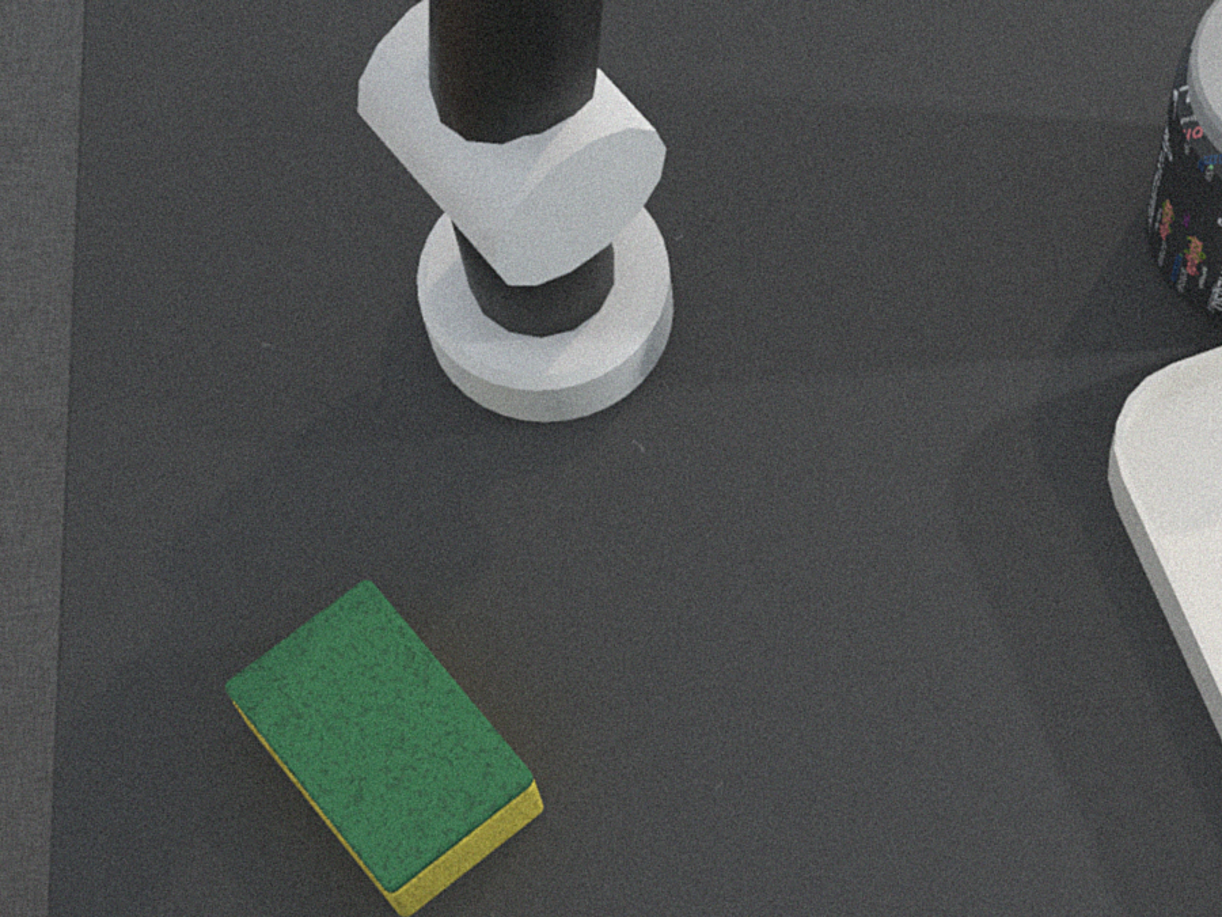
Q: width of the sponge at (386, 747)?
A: about 6.2 cm
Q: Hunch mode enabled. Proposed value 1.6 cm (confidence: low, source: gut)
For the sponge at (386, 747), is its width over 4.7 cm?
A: yes
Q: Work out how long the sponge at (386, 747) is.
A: about 10.1 cm
